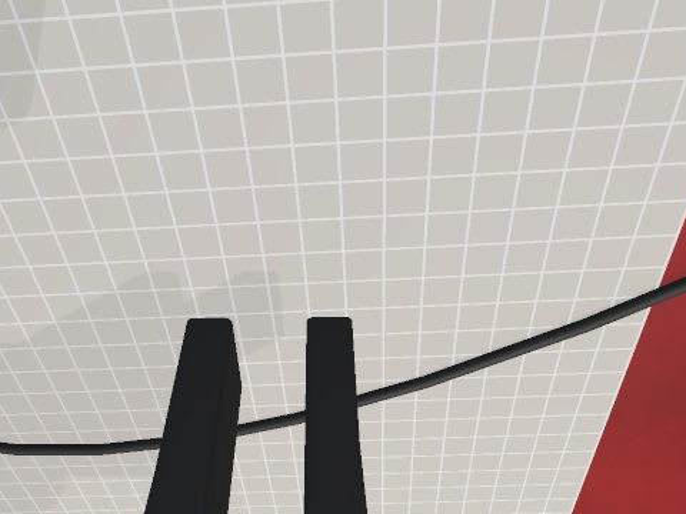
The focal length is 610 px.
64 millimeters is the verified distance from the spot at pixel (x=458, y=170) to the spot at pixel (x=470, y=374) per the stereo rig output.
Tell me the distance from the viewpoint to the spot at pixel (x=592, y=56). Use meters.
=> about 0.111 meters
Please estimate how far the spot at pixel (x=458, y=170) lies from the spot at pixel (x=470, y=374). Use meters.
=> 0.064 meters
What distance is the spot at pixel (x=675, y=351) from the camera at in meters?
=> about 0.162 meters
